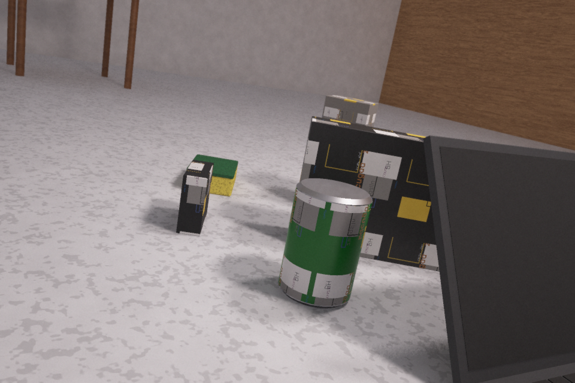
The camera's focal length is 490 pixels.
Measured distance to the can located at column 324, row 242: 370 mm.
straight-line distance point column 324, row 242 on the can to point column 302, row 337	72 mm
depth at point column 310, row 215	370 mm
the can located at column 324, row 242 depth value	370 mm
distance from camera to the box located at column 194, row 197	477 mm
